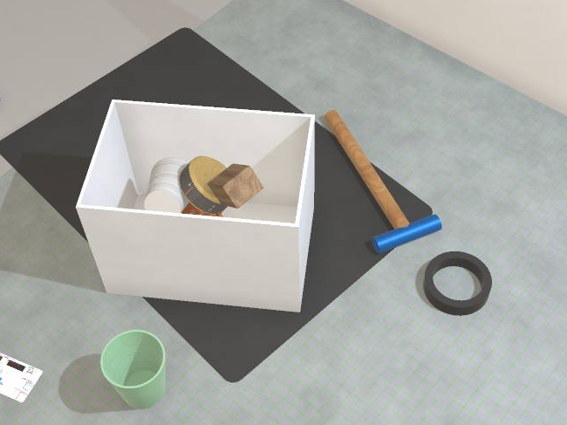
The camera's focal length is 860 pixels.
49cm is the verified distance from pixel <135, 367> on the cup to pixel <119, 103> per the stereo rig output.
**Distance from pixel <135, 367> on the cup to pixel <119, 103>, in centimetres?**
49cm

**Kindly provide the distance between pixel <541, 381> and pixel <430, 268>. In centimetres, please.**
roughly 29cm

